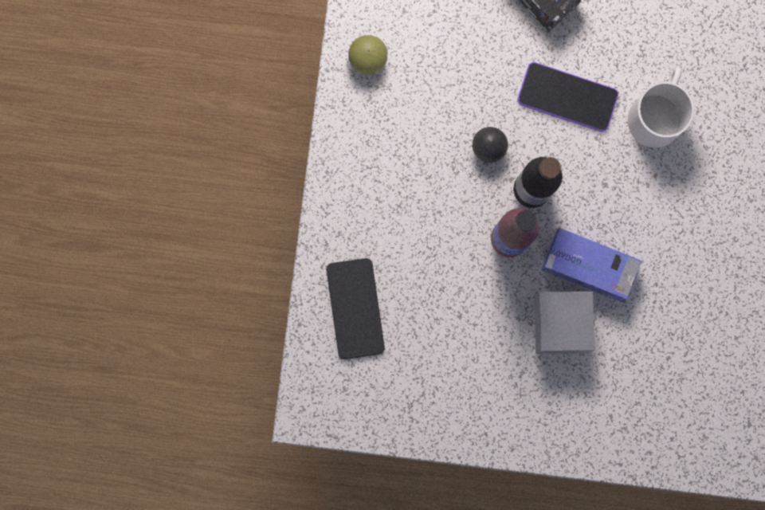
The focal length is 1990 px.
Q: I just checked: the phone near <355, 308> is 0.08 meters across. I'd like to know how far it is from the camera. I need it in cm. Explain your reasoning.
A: Real size = 8.0 cm (given)
Edges: (332, 311), (377, 305)
Size in pixels = sqrt((377 - 332)**2 + (311 - 305)**2) = 45 px
Distance = focal length * real size / size in pixels = 1990 * 8.0 / 45 = 353.8 cm
